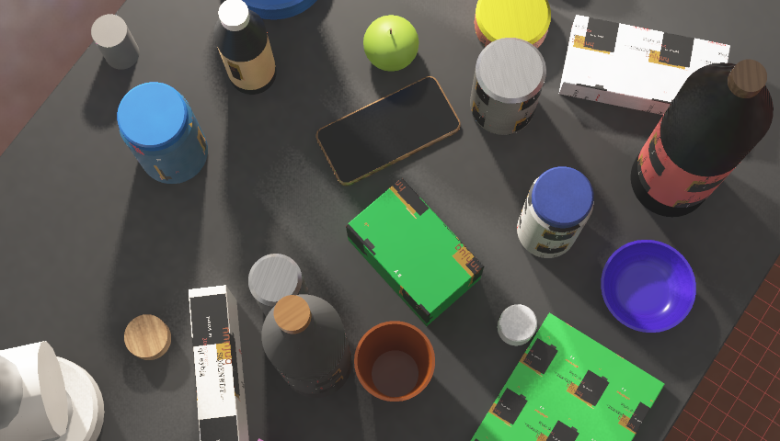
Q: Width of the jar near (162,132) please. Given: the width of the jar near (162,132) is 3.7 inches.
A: It's 3.7 inches, as stated.
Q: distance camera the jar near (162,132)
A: 60.7 inches from the camera.
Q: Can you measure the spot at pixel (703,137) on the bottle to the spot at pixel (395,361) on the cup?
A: I get 20.4 inches.
